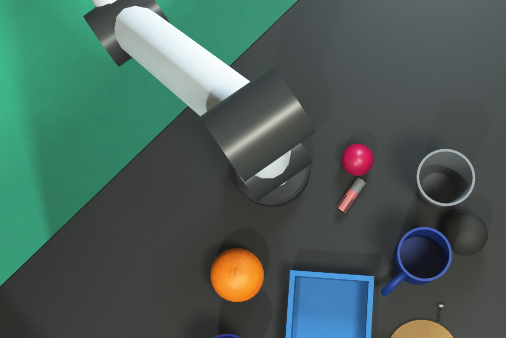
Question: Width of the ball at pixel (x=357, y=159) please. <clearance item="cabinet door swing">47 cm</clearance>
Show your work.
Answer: Distance from the camera ≈ 132.4 cm
Edge pixels: (341, 159), (373, 159)
Span in the image = 373 - 341 = 32 px
Focal length ≈ 1000 px
Physical span = distance from the camera · span in the image / focal length = 132.4 · 32 / 1000 = 4.2 cm
